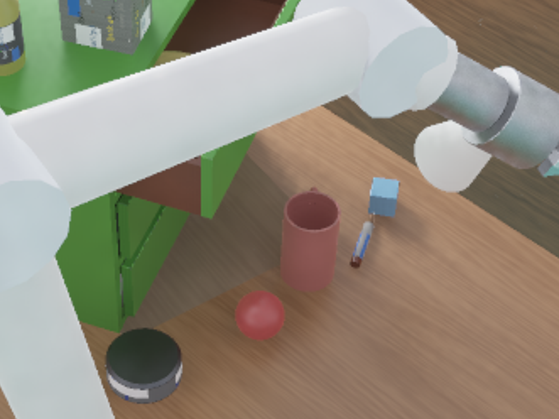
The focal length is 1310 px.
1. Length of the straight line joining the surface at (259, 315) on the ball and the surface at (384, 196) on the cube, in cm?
around 25.9 cm
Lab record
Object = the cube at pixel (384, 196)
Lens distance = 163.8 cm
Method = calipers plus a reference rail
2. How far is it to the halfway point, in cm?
81.9 cm
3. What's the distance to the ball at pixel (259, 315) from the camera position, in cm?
around 147.7 cm
